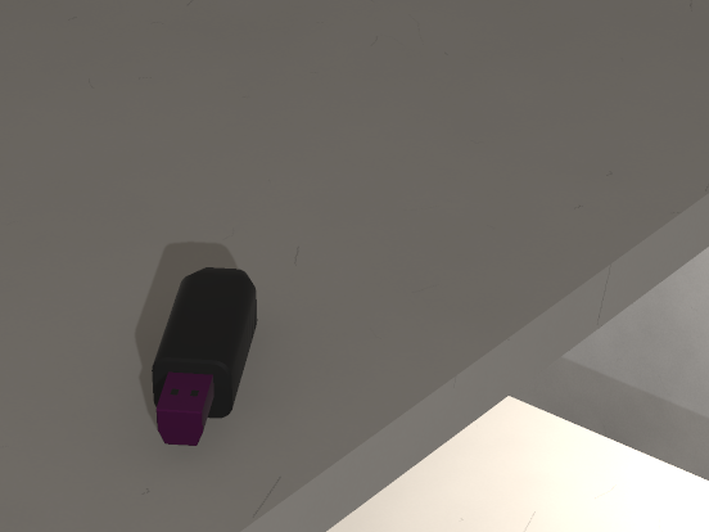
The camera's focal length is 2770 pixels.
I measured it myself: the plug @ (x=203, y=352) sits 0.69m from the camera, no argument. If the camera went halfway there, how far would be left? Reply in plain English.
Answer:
It works out to 0.345m.
